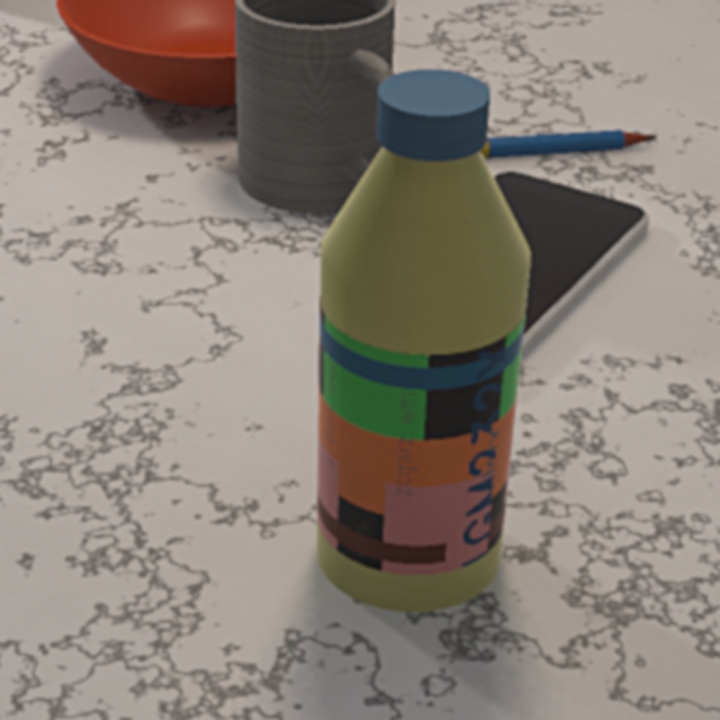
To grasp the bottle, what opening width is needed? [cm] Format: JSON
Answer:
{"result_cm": 5.8}
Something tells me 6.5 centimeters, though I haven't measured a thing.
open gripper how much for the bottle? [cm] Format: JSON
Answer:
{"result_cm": 5.8}
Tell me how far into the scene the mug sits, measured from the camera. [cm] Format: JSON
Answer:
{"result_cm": 69}
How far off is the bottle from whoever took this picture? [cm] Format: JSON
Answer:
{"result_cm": 45.9}
